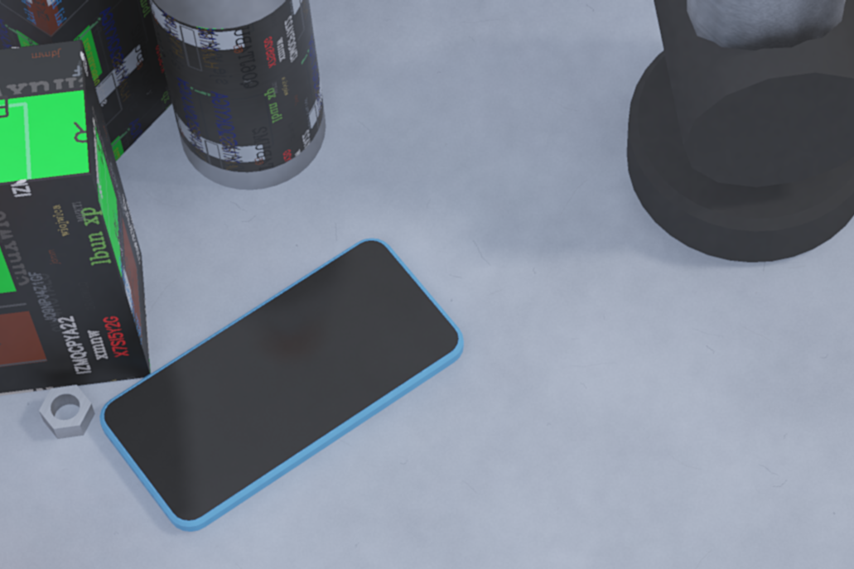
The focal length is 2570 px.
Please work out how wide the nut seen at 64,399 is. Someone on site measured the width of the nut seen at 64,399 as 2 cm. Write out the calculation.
True size ≈ 2.0 cm, as given
There's nothing to calculate: the width is 2.0 cm.
